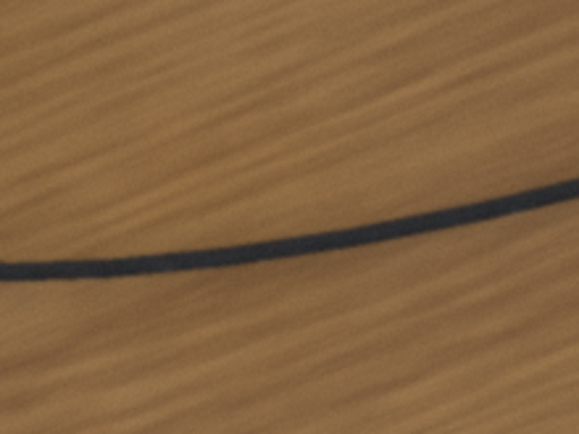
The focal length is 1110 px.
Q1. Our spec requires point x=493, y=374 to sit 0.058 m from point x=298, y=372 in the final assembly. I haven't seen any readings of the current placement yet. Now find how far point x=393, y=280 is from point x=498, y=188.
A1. roughly 0.039 m

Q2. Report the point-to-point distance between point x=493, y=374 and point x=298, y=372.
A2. roughly 0.057 m

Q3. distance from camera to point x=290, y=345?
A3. roughly 0.326 m

